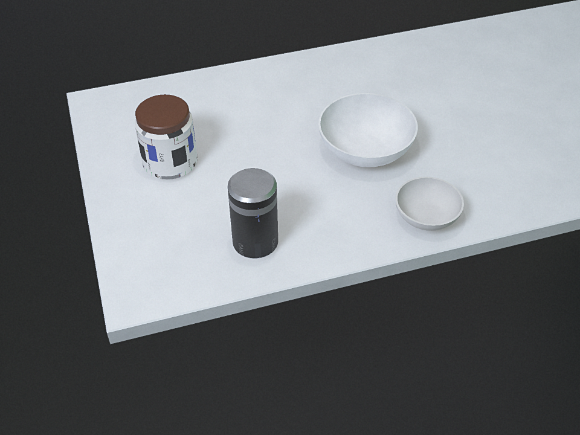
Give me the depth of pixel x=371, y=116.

Estimated at 51.1 in.

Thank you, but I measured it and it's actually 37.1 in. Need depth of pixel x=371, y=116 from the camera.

It's 37.1 in.

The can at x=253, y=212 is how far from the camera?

It's 29.8 in away.

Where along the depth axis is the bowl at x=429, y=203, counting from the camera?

Depth: 33.8 in.

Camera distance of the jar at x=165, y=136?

The depth is 33.2 in.

